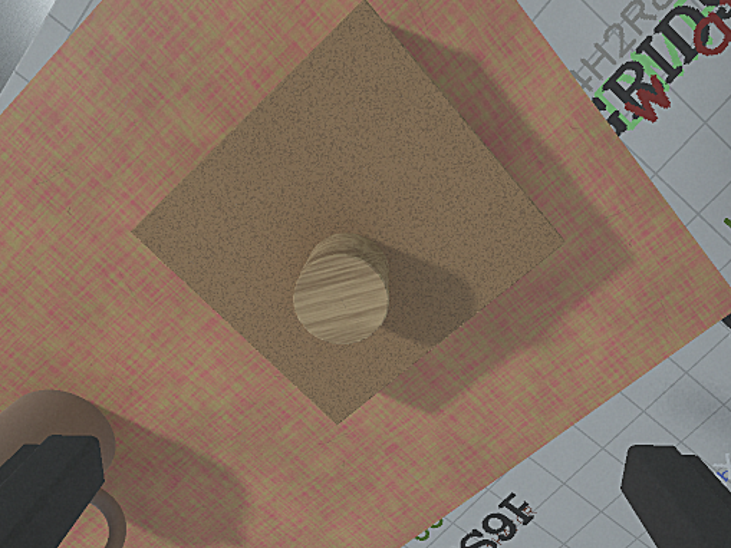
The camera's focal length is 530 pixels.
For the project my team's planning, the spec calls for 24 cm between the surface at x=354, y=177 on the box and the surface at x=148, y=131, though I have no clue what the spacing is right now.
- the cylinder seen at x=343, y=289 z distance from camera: 22.5 cm
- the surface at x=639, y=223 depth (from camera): 30.3 cm
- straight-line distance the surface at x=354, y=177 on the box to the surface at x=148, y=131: 12.9 cm
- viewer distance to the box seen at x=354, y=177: 24.9 cm
